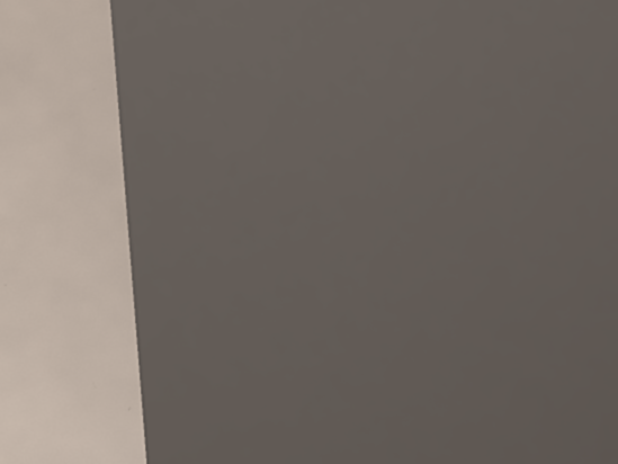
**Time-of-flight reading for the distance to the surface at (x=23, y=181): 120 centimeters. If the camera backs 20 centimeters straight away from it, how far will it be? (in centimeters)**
It works out to 140 centimeters.

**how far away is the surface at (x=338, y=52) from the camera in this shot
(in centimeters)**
It's 67.3 centimeters away.

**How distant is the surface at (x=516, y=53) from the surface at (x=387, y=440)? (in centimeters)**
I get 20.5 centimeters.

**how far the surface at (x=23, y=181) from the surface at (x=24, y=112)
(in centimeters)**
Straight line: 4.2 centimeters.

